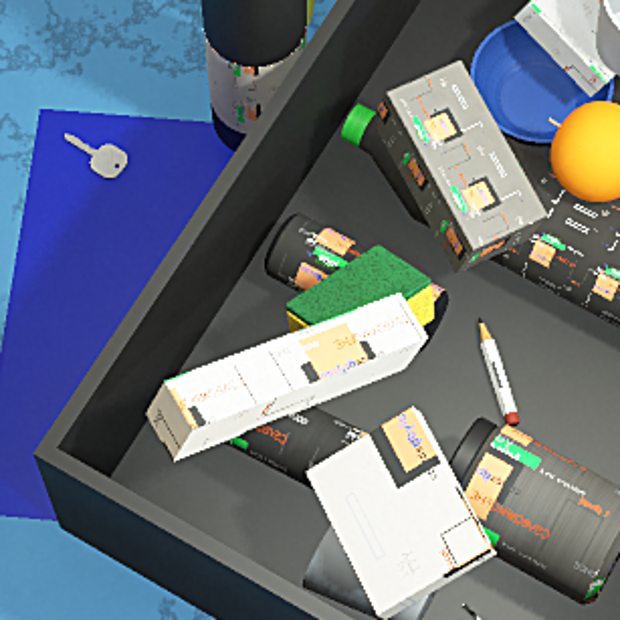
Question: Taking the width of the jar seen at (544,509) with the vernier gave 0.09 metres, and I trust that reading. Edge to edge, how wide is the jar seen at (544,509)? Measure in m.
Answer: Edge to edge, the jar seen at (544,509) spans 0.09 metres.

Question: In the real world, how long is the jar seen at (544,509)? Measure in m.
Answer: The overall length of the jar seen at (544,509) works out to 0.14 metres.

